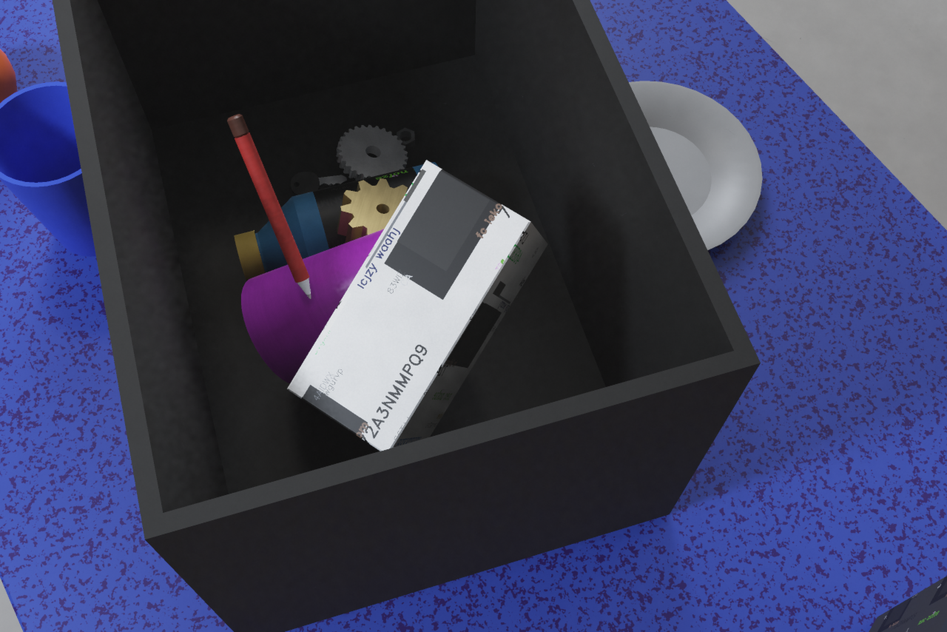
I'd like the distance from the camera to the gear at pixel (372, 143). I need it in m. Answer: Maybe 0.75m.
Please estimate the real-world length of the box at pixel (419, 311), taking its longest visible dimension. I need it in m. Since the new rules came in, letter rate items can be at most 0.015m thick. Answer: About 0.128m.
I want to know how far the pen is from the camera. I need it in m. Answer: The depth is 0.57m.
